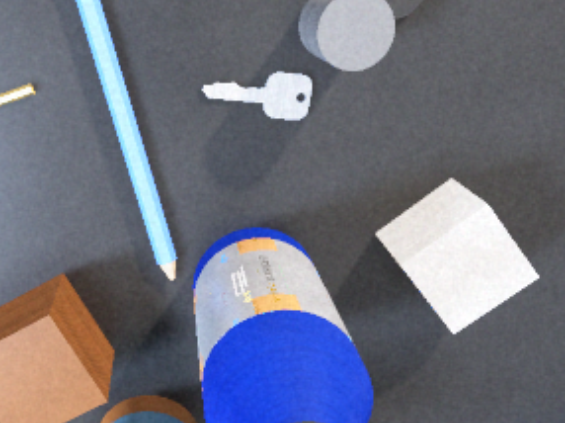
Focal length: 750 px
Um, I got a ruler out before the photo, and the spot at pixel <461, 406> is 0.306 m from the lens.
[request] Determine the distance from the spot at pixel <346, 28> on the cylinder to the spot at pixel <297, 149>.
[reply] It comes to 0.053 m.
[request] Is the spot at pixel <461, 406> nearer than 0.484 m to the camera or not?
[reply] yep
